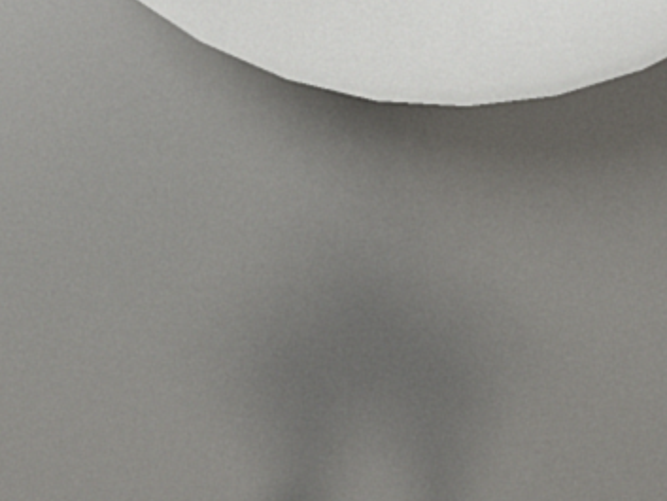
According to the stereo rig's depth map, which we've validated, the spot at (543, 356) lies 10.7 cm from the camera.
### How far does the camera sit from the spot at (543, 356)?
10.7 cm

